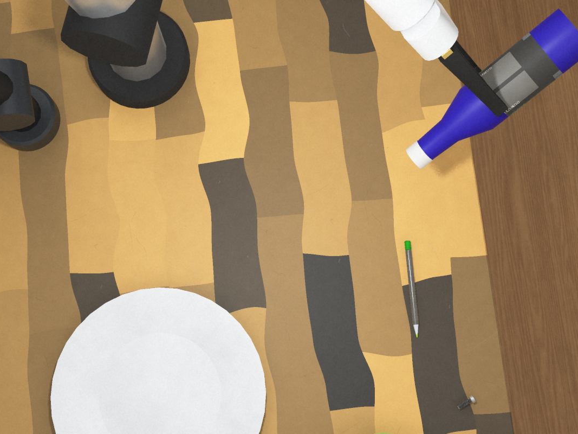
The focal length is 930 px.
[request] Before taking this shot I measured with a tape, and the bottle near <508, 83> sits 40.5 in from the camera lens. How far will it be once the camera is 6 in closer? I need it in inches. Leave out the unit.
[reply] 34.5
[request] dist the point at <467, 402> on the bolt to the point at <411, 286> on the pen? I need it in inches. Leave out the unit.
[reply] 6.2
